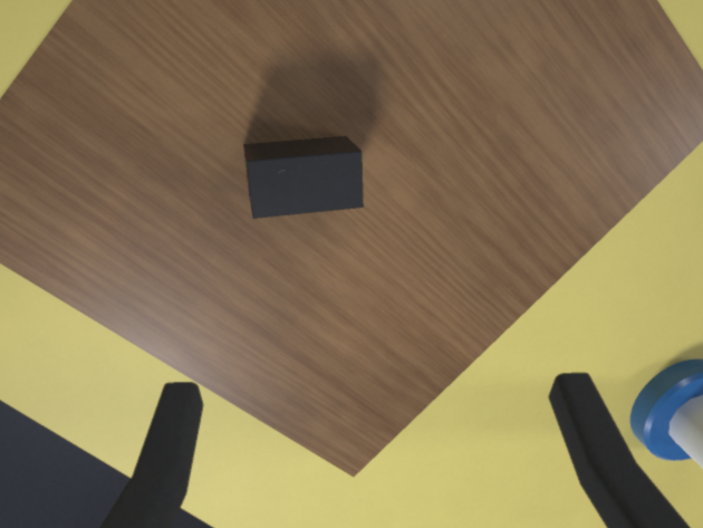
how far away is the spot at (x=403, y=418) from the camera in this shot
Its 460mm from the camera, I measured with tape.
460mm.
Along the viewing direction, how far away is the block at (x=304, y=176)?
320mm from the camera.
